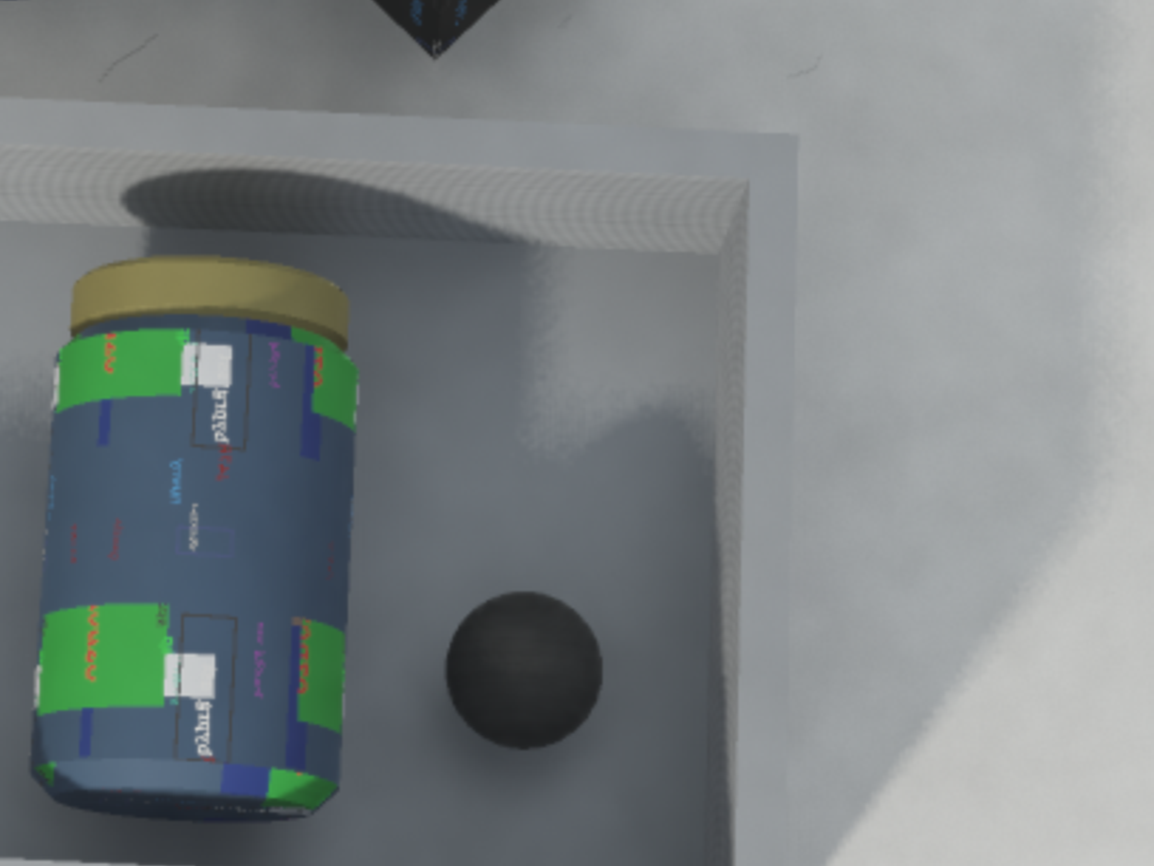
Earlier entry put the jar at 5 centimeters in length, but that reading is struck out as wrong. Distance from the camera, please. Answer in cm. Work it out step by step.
Real size ~ 13.9 cm
Edge pixels: (181, 820), (217, 258)
Size in the image = sqrt((217 - 181)**2 + (820 - 258)**2) = 563 px
Focal length ~ 3970 px
Distance = focal length * real size / size in the image = 3970 * 13.9 / 563 = 98.0 cm
